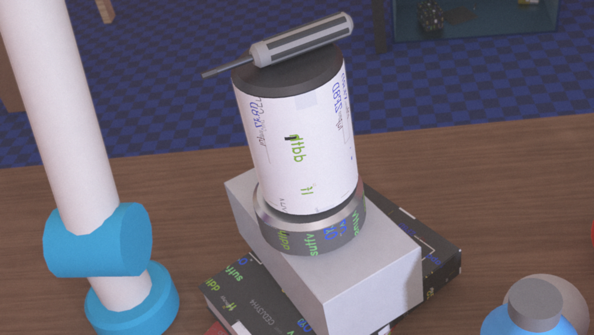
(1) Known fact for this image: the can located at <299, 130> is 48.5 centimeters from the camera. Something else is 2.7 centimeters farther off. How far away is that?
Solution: Going by the figure you gave, it's 51.2 centimeters.
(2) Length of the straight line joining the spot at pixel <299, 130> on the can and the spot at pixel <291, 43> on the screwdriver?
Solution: I get 6.8 centimeters.
